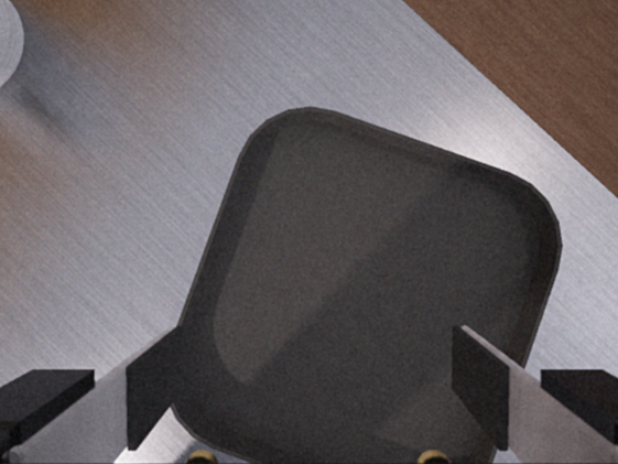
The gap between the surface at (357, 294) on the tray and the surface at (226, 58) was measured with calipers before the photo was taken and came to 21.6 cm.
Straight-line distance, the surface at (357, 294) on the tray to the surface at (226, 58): 21.6 cm.
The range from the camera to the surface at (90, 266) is 26.8 cm.
